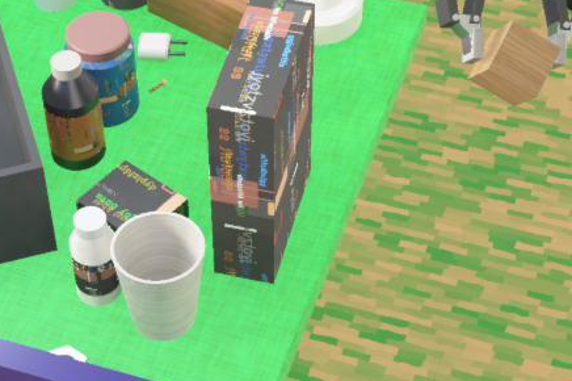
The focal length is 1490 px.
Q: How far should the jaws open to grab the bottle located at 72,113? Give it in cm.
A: 5.7 centimeters.
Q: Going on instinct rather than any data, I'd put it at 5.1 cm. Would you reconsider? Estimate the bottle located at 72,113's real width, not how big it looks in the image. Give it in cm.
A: 5.7 centimeters.
